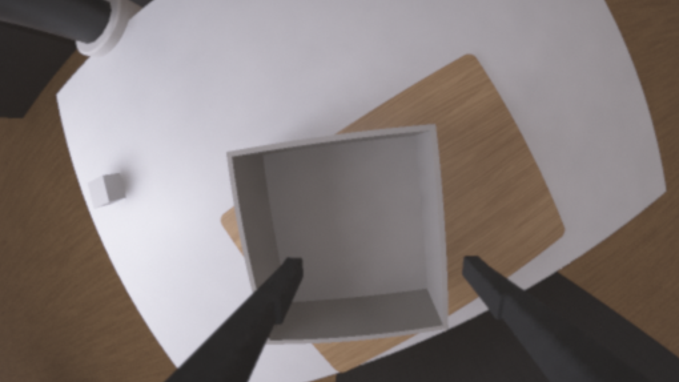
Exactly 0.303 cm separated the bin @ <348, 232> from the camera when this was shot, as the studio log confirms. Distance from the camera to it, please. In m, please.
It looks closer to 0.303 m, so I'd double-check that 0.303 cm.
